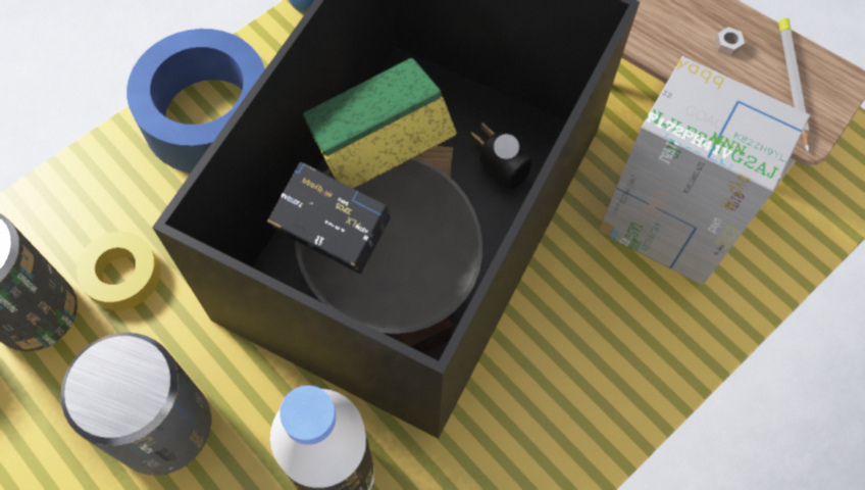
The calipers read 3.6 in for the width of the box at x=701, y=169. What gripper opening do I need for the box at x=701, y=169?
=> According to the information above, 3.6 in.
